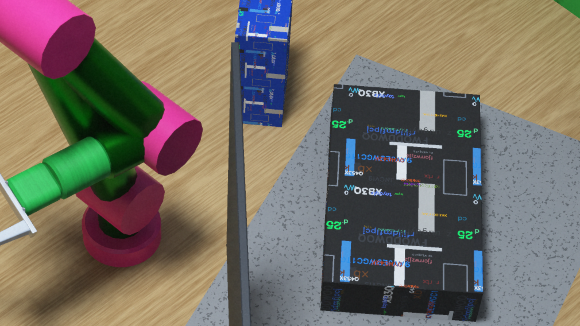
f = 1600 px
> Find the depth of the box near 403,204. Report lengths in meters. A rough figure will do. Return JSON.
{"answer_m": 1.9}
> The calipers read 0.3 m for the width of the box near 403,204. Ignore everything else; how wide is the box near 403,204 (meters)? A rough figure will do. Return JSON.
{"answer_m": 0.3}
